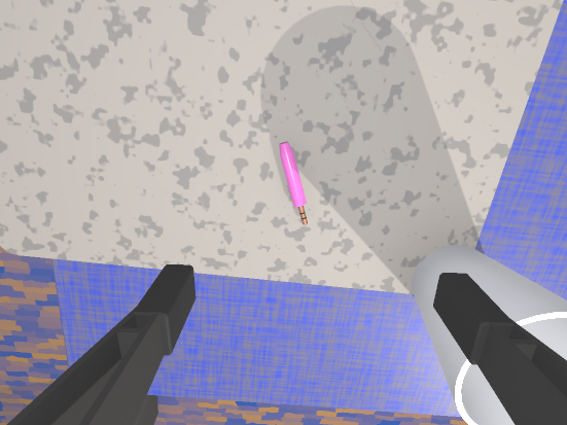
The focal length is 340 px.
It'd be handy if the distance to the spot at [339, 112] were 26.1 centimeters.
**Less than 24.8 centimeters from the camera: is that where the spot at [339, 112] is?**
Yes

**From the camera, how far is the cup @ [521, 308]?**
14.8 centimeters

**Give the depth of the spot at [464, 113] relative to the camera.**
19.7 centimeters

